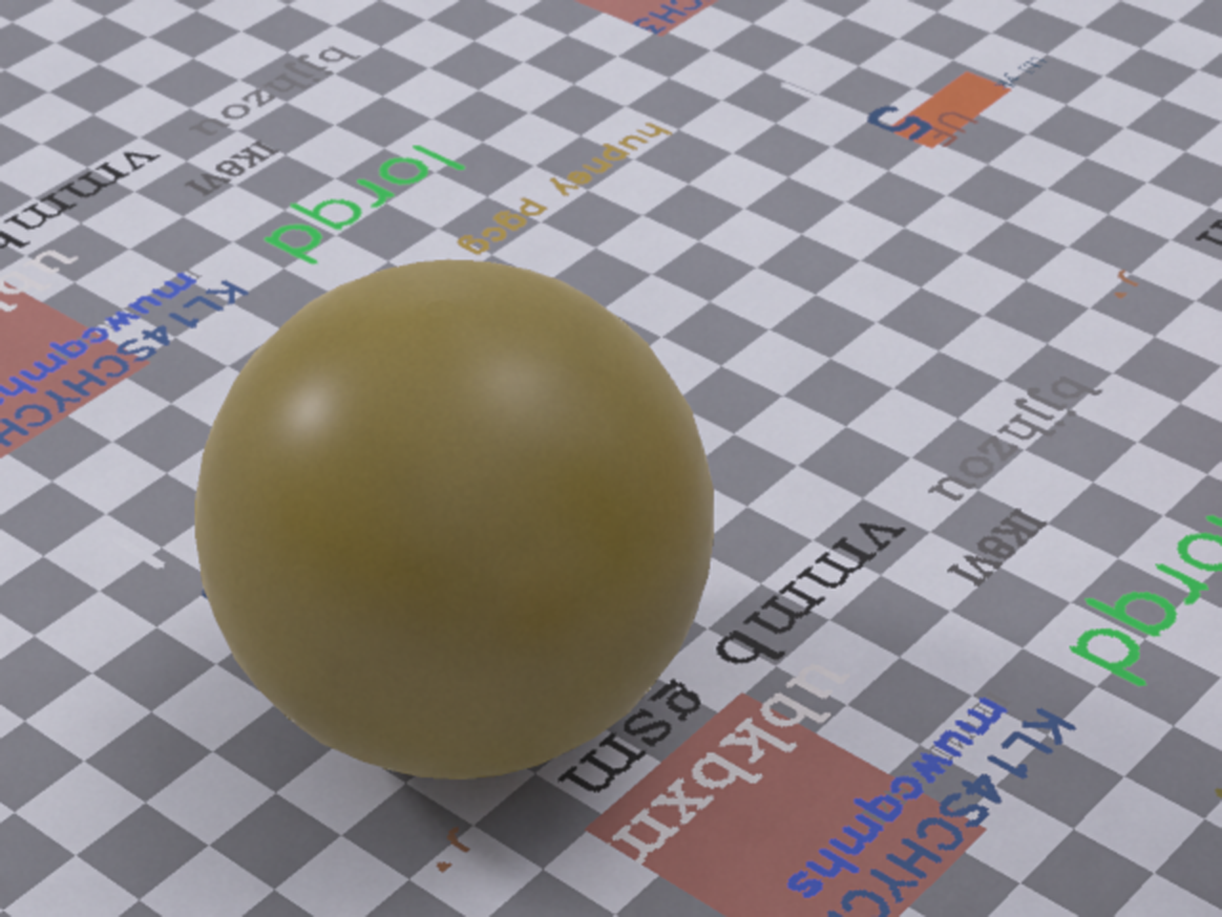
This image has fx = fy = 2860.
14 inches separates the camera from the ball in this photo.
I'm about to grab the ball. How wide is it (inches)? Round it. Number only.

3

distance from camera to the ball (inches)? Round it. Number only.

14

